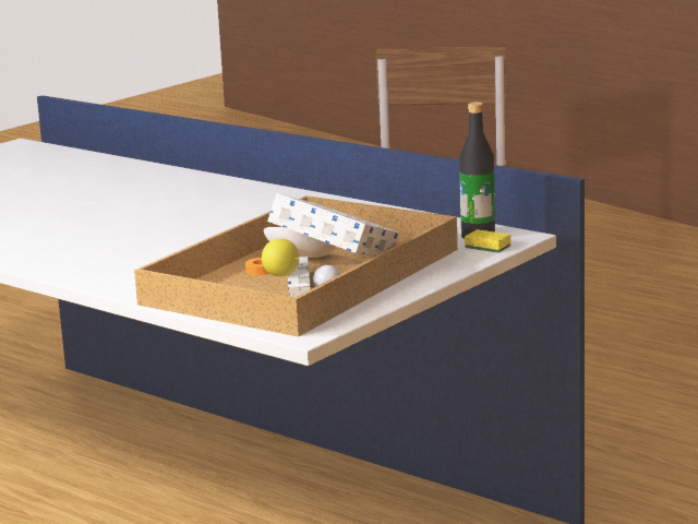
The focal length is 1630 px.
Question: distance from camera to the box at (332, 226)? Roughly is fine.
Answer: 3.3 metres.

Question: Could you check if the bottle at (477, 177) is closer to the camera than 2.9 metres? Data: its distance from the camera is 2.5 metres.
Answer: Yes.

